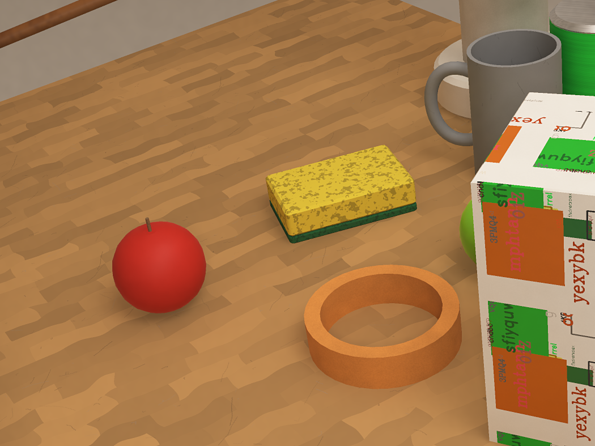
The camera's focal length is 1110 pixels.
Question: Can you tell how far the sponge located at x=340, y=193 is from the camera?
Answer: It's about 81.4 centimetres away.

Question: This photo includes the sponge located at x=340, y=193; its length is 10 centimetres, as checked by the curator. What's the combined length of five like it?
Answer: It works out to 50 centimetres.

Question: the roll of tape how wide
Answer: 8.9 centimetres

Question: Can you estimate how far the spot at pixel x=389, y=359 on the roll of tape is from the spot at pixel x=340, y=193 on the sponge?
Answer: I get 18.3 centimetres.

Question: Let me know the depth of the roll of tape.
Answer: 62.7 centimetres.

